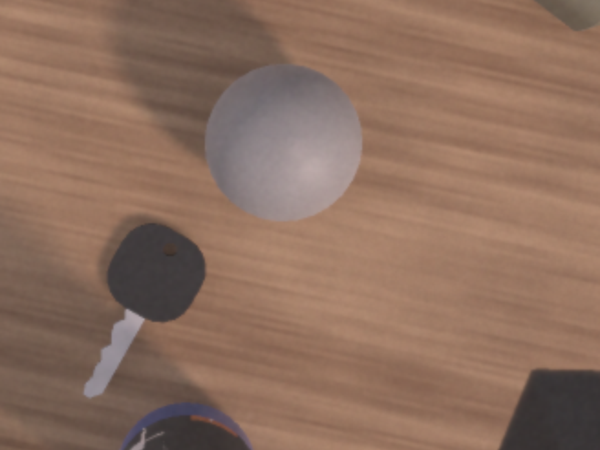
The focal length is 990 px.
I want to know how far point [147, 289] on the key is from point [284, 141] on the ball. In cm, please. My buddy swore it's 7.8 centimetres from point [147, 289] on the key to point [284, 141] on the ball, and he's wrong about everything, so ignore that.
6.7 centimetres

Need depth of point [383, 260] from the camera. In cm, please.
29.5 centimetres

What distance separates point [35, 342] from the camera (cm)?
28.5 centimetres

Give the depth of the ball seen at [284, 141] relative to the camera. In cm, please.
24.8 centimetres

